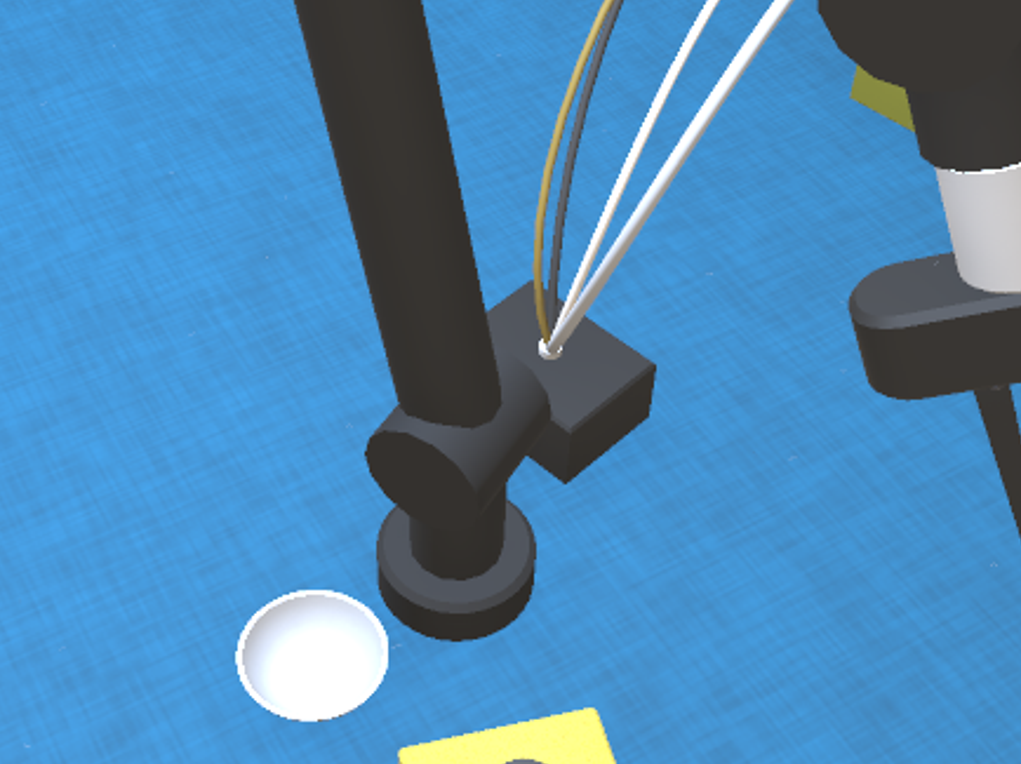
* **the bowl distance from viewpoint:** 91cm
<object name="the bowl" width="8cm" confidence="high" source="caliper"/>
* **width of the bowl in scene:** 8cm
